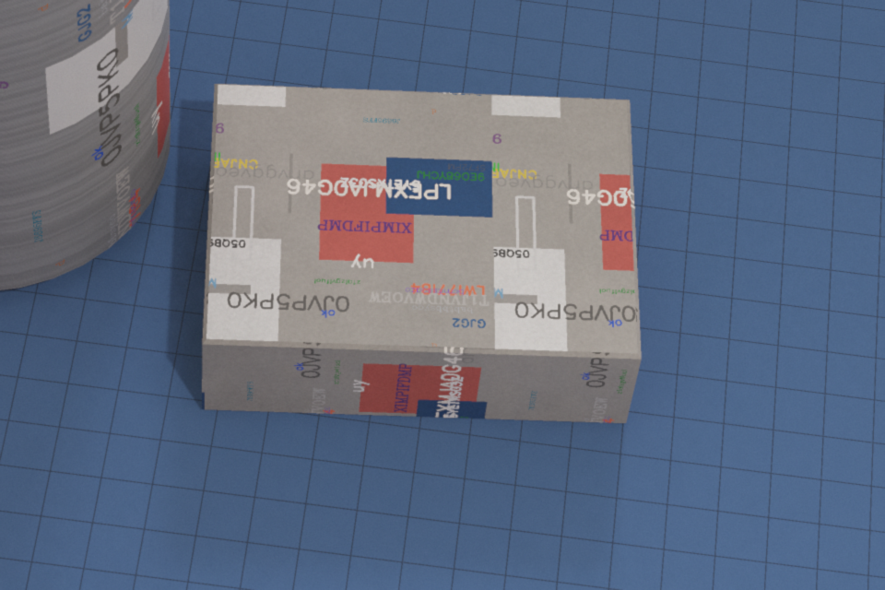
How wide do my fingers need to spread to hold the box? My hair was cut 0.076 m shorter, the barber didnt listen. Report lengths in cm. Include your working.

Depth ≈ 61.8 cm
Endpoints: (207, 246), (636, 260)
Size in pixels = sqrt((636 - 207)^2 + (260 - 246)^2) = 429 px
Focal length ≈ 3040 px
True size = depth * size in pixels / focal length = 61.8 * 429 / 3040 = 8.7 cm
